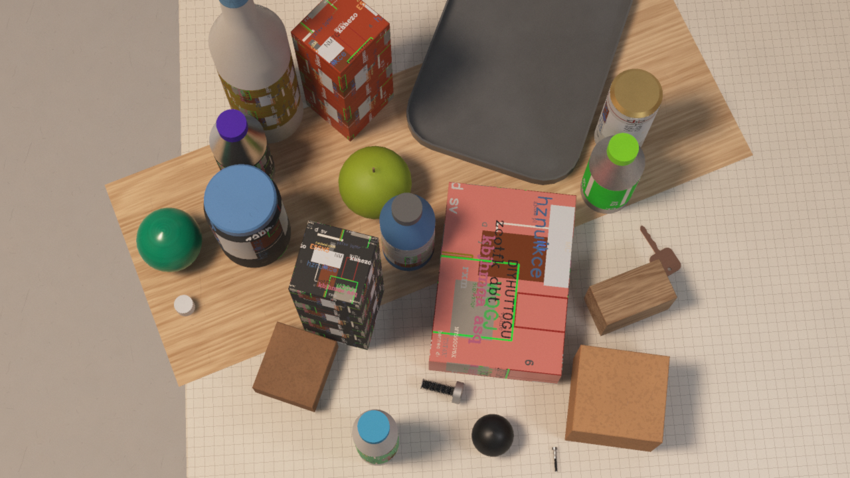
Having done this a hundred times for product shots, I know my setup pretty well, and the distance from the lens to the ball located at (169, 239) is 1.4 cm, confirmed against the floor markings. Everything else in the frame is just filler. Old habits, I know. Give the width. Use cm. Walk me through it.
1.4 cm can't be right, so I'll go by the picture.
Distance from the camera ~ 136.9 cm
Endpoints: (138, 229), (199, 250)
Apparent size = sqrt((199 - 138)**2 + (250 - 229)**2) = 65 px
Focal length ~ 1330 px
Actual size = distance from the camera * apparent size / focal length = 136.9 * 65 / 1330 = 6.7 cm
